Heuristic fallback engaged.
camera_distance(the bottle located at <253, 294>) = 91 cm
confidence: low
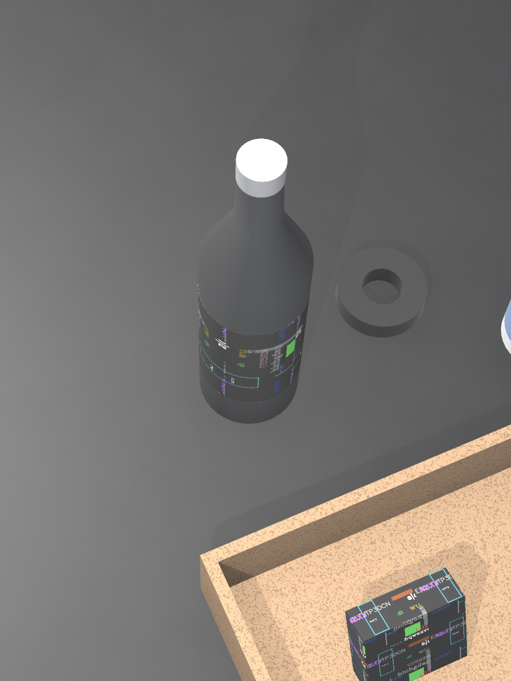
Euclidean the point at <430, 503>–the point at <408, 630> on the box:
13.4 cm.
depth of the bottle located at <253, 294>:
89.4 cm.
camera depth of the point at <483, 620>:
100.2 cm.
